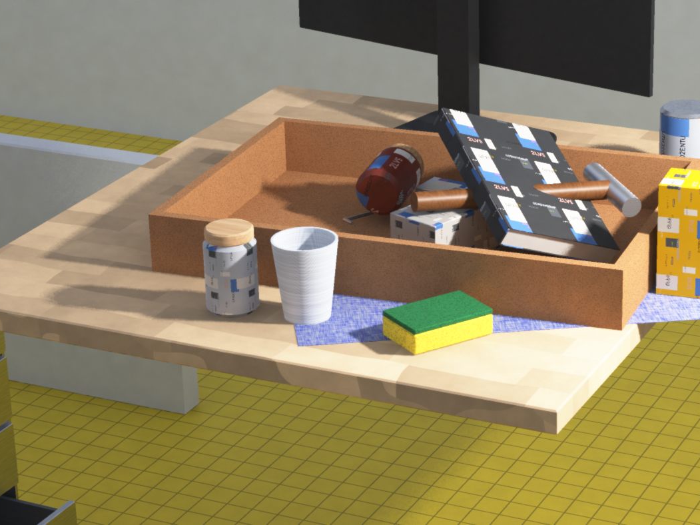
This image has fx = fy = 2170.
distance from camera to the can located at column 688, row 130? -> 2.85 m
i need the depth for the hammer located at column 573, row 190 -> 2.68 m
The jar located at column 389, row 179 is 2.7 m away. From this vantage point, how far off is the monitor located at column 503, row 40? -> 2.94 m
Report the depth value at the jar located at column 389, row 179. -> 2.7 m
